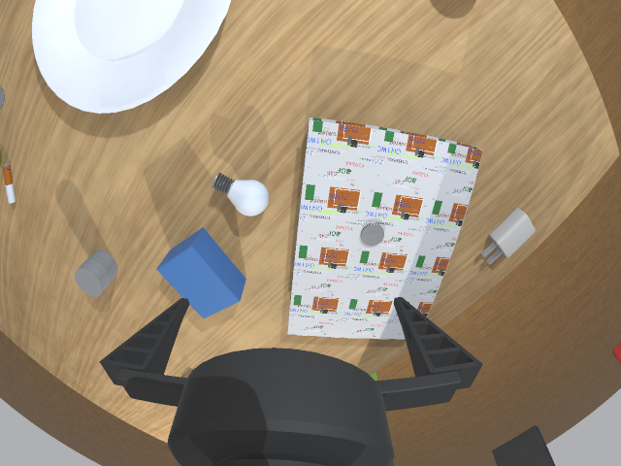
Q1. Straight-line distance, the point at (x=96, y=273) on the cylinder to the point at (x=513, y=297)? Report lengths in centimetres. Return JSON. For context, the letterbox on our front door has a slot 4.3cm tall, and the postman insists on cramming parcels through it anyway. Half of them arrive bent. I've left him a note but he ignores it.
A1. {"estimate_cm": 139.6}

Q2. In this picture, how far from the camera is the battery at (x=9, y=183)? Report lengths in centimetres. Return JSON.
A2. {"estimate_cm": 21.7}

